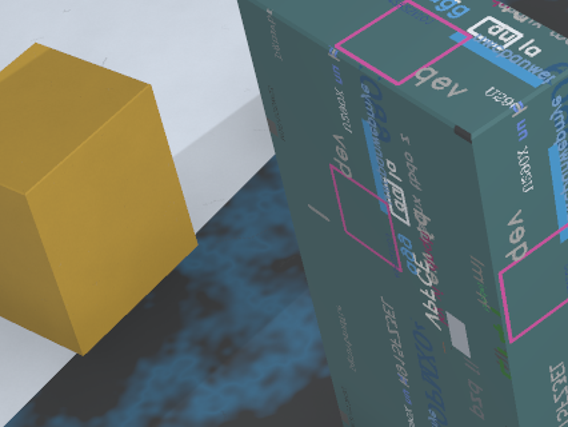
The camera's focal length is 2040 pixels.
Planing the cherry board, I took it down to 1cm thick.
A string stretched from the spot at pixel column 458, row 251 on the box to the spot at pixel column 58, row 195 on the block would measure 19.5cm.
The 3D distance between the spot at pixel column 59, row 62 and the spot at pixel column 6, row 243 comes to 6.6cm.
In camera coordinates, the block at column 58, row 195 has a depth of 65.2cm.
